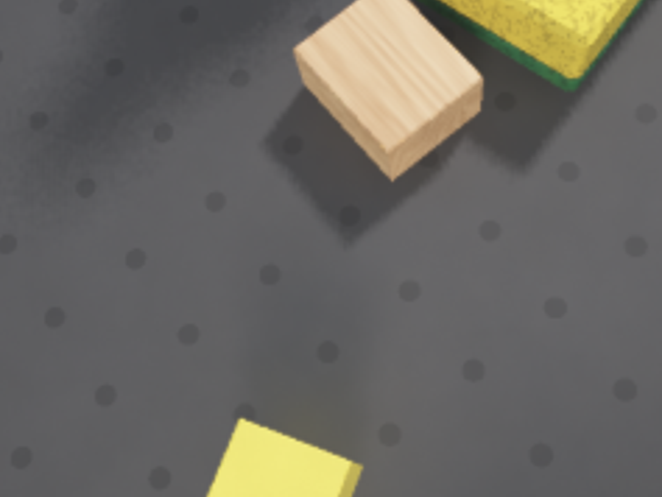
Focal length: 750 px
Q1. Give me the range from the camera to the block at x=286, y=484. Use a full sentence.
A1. The block at x=286, y=484 is at a depth of 176 millimeters.

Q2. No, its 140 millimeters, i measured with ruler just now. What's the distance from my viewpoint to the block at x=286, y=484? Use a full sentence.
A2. Seen from the camera, the block at x=286, y=484 lies at a depth of 140 millimeters.

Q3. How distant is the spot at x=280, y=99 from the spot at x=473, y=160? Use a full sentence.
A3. Taking depth into account, the spot at x=473, y=160 and the spot at x=280, y=99 are 50 millimeters apart.

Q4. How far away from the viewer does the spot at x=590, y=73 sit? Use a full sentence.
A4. The spot at x=590, y=73 sits 182 millimeters from the camera.

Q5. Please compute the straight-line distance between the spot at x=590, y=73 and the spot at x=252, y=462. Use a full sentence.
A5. In the real scene, the spot at x=590, y=73 and the spot at x=252, y=462 are separated by 120 millimeters, point to point.

